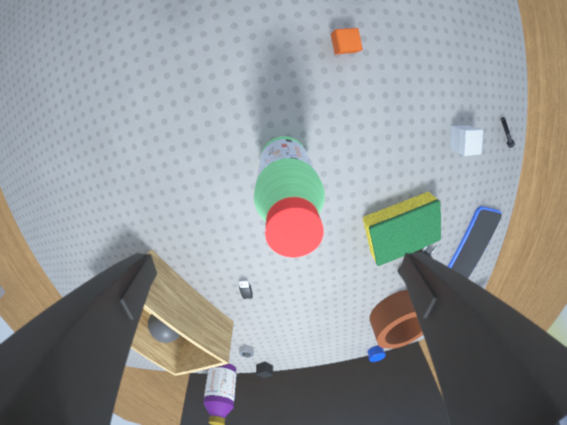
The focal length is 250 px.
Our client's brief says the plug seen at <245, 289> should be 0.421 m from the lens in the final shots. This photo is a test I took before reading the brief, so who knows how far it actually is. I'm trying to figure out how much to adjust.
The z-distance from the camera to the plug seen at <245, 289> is 0.325 m.
